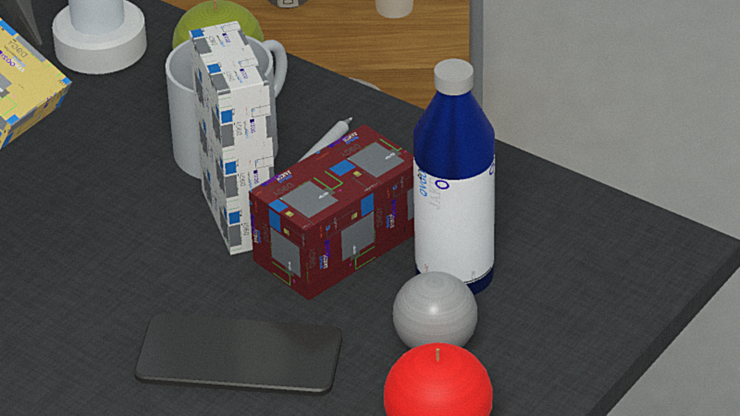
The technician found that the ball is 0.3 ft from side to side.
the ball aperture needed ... 0.3 ft.
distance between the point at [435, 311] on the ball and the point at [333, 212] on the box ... 0.6 ft.
